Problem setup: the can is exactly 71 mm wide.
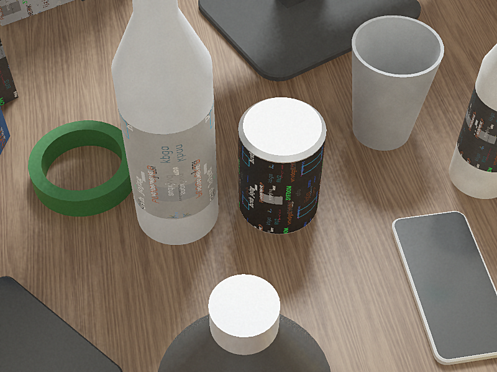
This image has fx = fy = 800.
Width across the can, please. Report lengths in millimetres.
71 mm.
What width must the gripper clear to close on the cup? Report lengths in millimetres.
72 mm.
